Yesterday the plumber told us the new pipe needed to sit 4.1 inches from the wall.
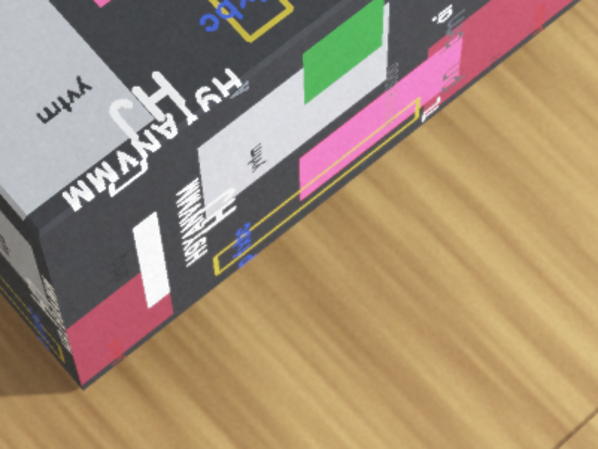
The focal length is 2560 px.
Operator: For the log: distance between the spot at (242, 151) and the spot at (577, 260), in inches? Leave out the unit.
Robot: 3
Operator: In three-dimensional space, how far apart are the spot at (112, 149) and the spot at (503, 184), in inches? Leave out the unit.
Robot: 4
